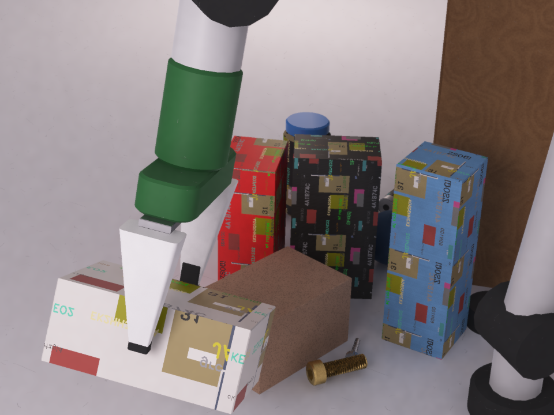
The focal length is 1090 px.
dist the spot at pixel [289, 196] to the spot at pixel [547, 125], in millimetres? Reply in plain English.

Roughly 371 millimeters in a straight line.

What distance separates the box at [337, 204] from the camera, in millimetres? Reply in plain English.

Close to 1202 millimeters.

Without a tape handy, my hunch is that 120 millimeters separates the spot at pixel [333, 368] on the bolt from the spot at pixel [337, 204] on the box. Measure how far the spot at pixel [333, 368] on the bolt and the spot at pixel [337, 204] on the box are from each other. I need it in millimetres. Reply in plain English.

Approximately 192 millimeters.

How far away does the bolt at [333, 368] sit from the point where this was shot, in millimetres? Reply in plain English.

Its depth is about 1110 millimeters.

